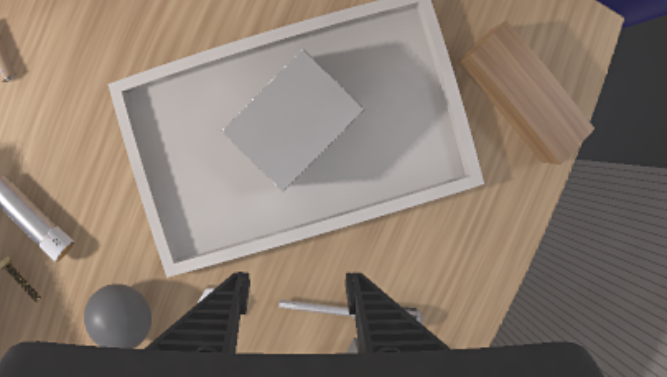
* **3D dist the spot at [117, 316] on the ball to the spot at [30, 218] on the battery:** 8.7cm
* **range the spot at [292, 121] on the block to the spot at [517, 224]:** 16.3cm
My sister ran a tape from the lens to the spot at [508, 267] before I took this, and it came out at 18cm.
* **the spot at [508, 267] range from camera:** 18cm
